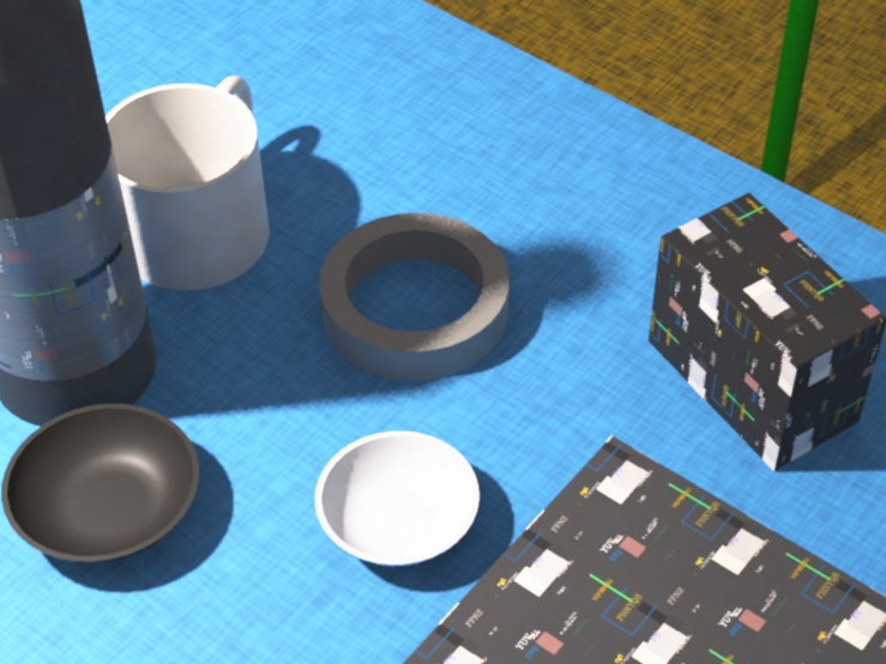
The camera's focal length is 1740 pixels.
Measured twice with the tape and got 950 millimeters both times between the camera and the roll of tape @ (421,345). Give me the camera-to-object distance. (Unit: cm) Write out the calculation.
Distance ~ 95.0 cm (given)
So the depth is 95.0 cm.
